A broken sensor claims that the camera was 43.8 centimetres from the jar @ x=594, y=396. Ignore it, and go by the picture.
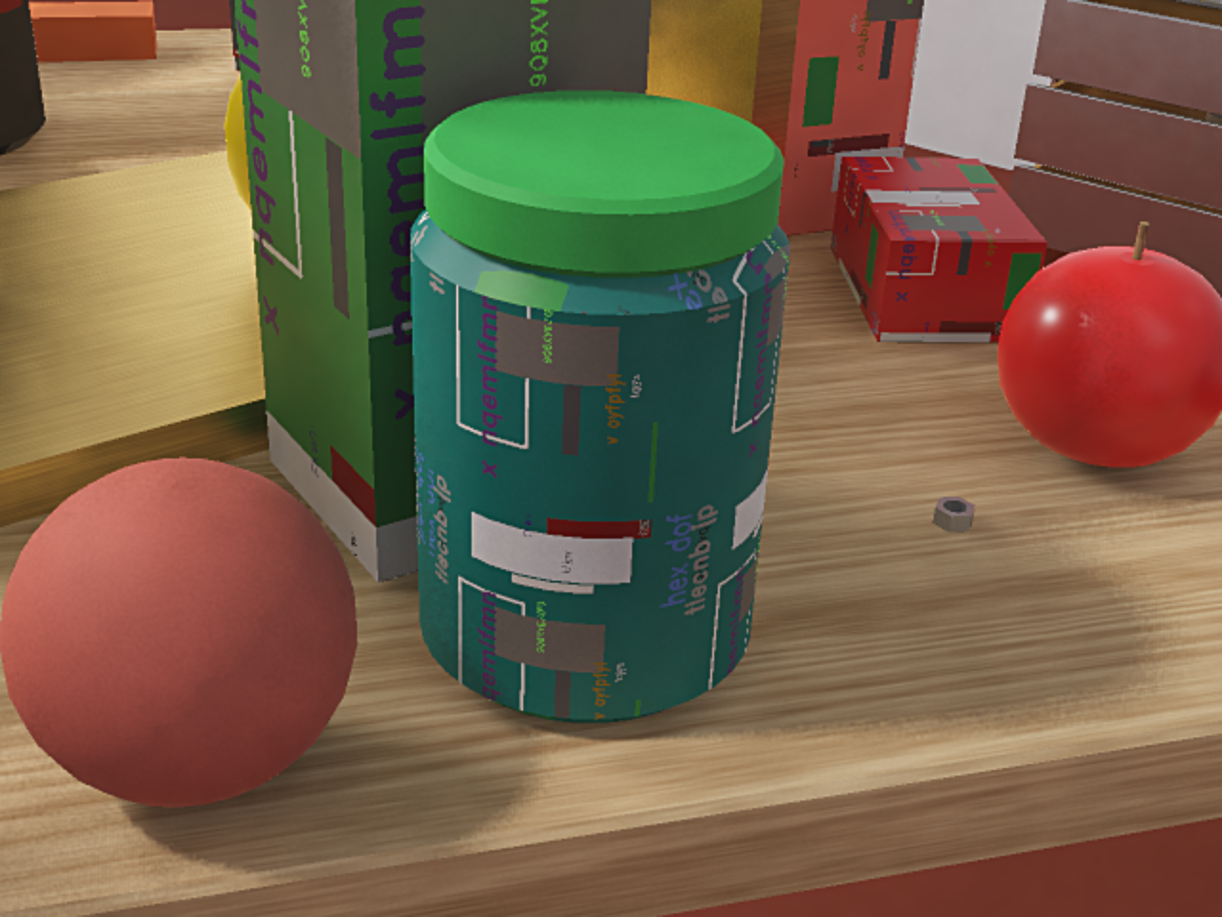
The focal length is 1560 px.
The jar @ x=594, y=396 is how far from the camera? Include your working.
Actual size ≈ 7.3 cm
Endpoints: (415, 406), (774, 406)
Apparent size = 774 − 415 = 359 px
Distance = focal length × actual size ÷ apparent size = 1560 × 7.3 ÷ 359 = 31.7 cm
